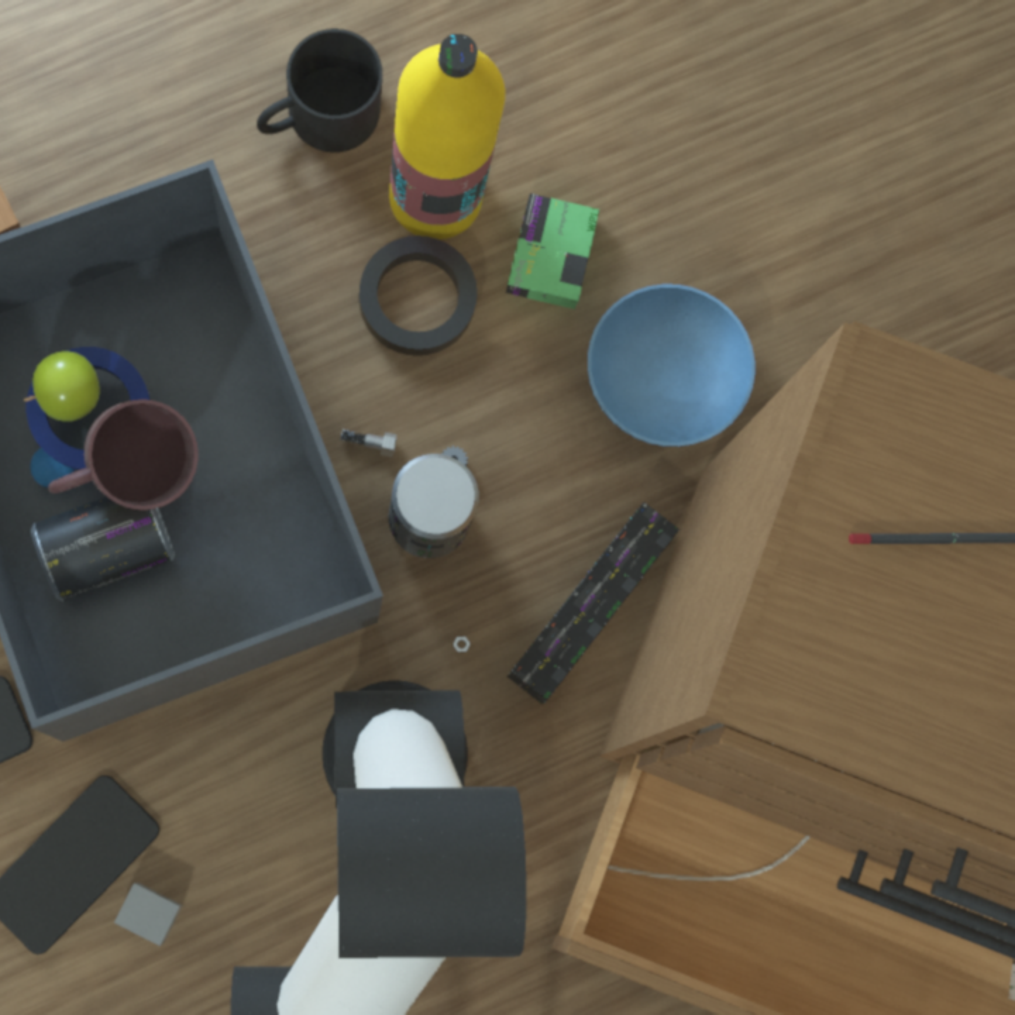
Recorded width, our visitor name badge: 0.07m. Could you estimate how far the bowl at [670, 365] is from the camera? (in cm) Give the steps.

Real size ≈ 14.9 cm
Opposite edges: (588, 365), (753, 365)
Size in the image = 753 − 588 = 165 px
Focal length ≈ 1820 px
Depth = focal length × real size ÷ size in the image = 1820 × 14.9 ÷ 165 = 164.4 cm
